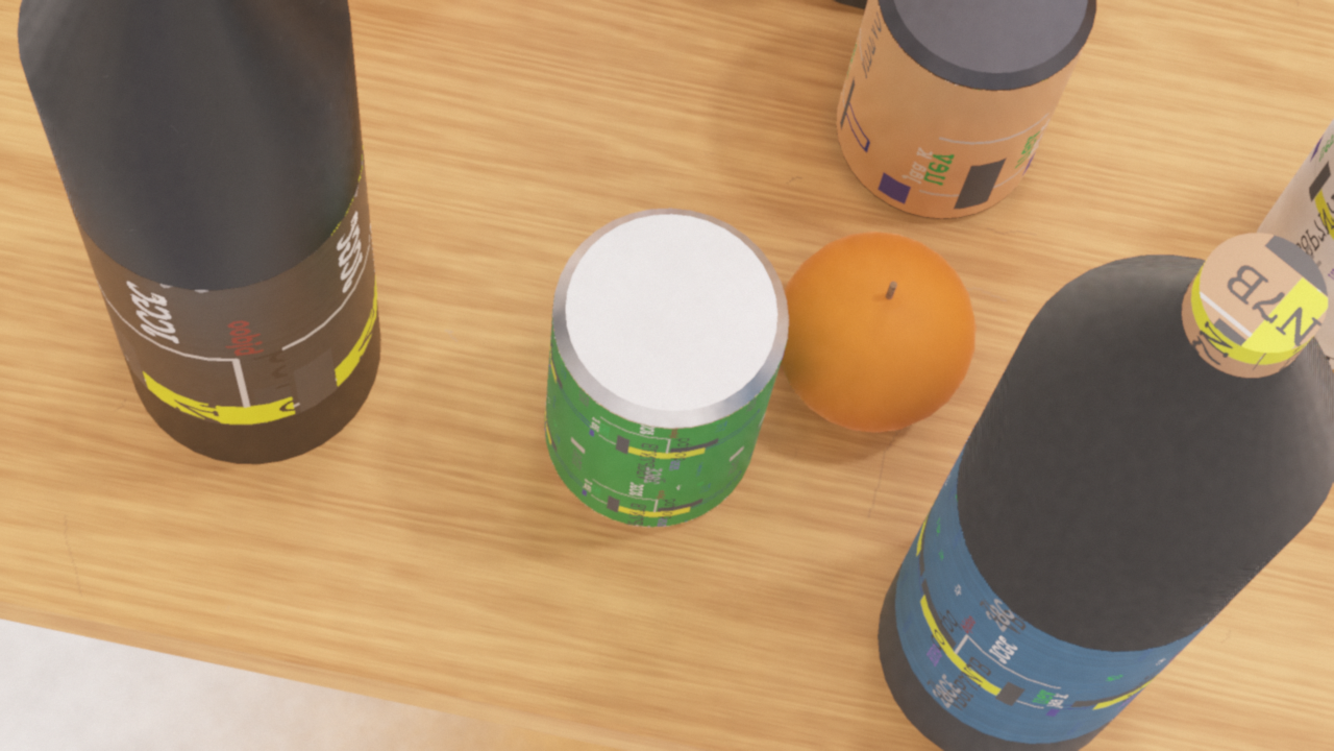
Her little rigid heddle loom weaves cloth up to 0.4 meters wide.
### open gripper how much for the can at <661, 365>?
0.071 meters

